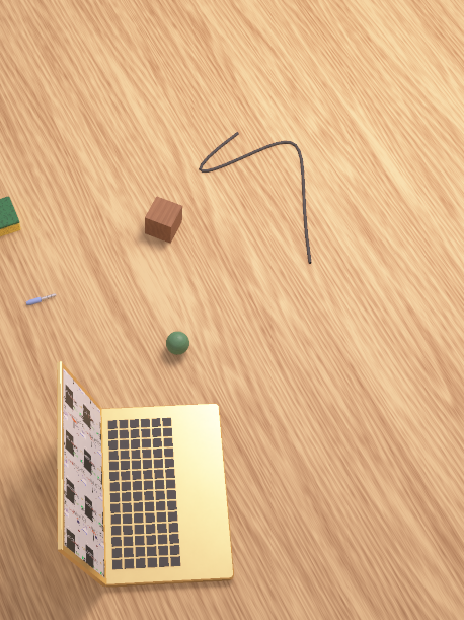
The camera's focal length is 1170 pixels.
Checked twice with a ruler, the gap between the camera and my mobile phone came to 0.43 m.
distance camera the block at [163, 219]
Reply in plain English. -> The depth is 2.22 m.
